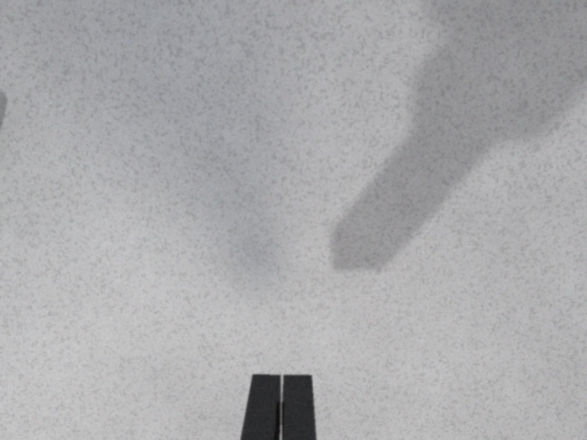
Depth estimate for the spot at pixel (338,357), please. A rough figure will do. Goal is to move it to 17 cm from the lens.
20 cm
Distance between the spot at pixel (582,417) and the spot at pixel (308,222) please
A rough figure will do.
16 cm
